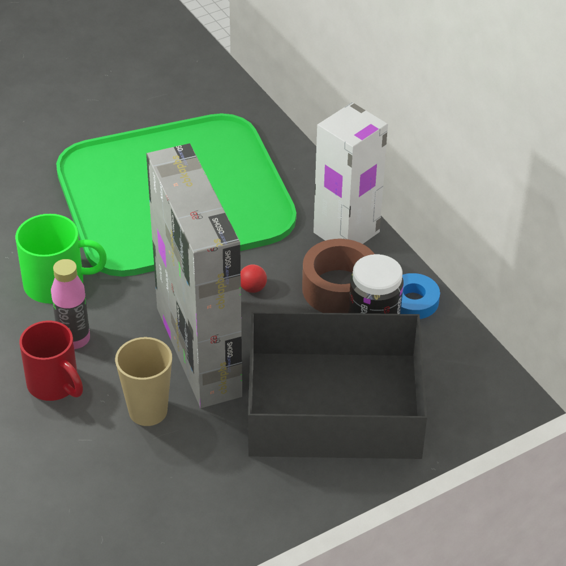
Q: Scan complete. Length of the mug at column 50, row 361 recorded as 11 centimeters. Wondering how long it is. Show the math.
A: True size ≈ 11.0 cm (from the question)
There's nothing to calculate: the length is 11.0 cm.
